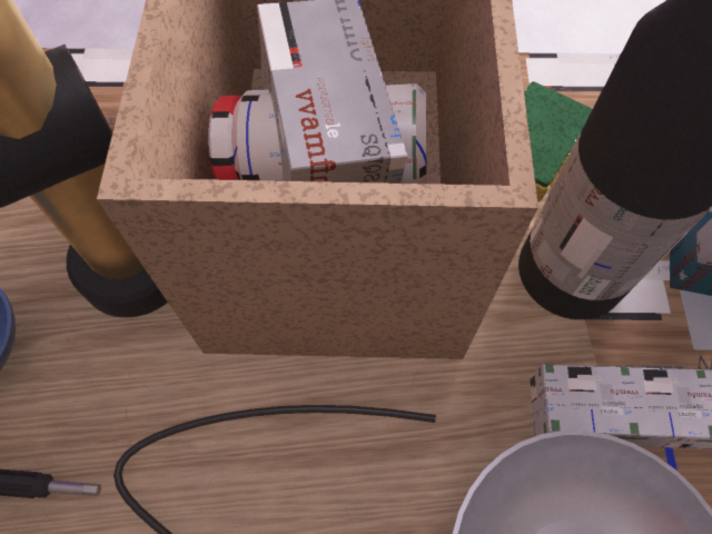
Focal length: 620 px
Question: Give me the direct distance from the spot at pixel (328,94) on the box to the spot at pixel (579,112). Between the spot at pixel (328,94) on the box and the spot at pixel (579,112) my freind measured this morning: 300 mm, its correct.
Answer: 300 mm

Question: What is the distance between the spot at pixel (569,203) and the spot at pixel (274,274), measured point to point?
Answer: around 203 mm

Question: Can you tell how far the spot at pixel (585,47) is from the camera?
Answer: around 1752 mm

